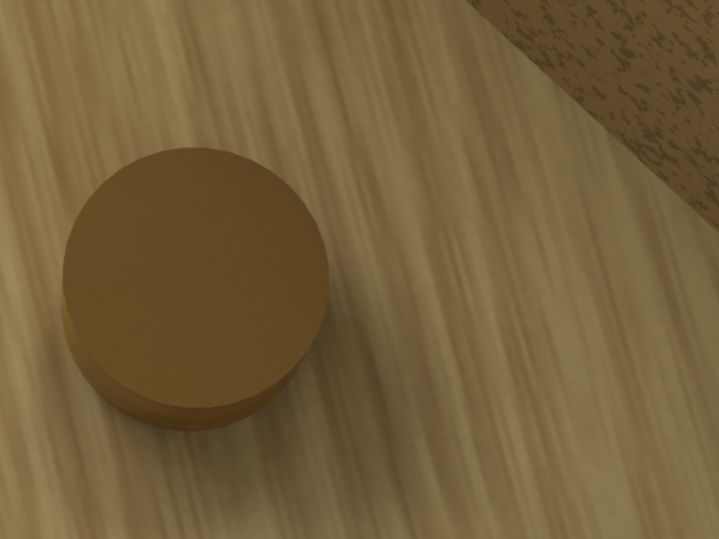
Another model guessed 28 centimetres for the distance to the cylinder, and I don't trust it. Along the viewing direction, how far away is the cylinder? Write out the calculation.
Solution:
Actual size ≈ 4.9 cm
Edge pixels: (61, 289), (329, 289)
Size in the image = 329 - 61 = 268 px
Focal length ≈ 2560 px
Depth = focal length · actual size / size in the image = 2560 · 4.9 / 268 = 46.8 cm
